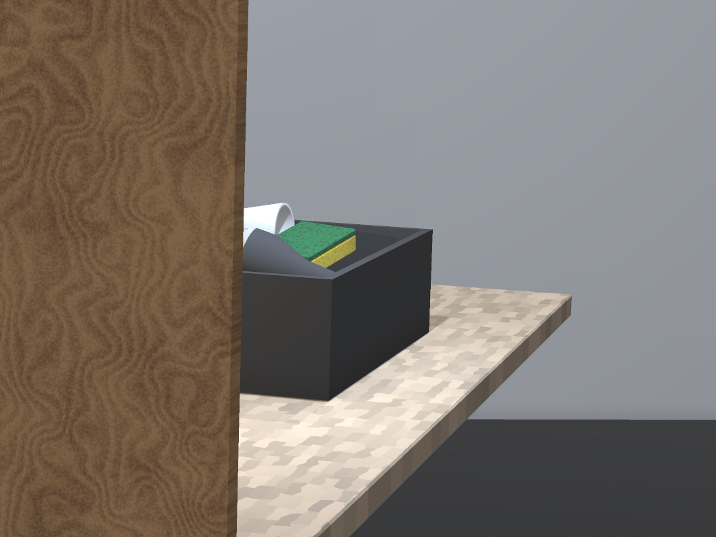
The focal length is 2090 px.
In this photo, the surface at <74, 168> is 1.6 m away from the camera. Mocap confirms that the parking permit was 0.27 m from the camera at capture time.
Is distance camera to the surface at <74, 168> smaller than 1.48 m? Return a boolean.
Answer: False
